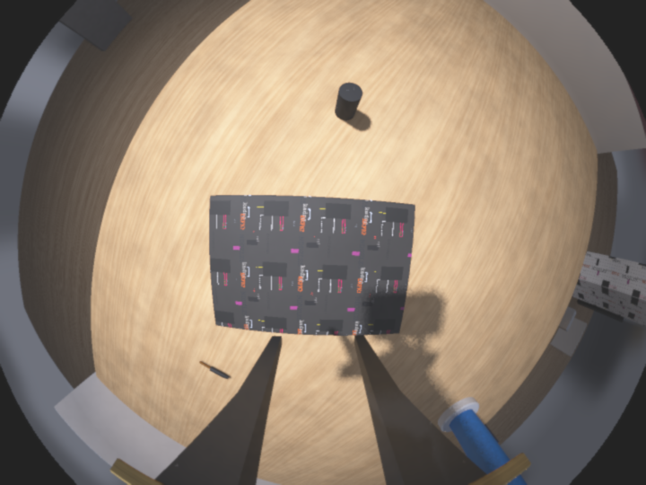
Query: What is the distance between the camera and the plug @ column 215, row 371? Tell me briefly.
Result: 233mm.
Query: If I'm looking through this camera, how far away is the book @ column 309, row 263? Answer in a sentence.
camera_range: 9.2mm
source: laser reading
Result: I think there's been a mix-up: it looks like 197mm, not 9.2mm.
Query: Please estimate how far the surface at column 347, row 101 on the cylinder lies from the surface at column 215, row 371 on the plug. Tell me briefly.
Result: Roughly 356mm.
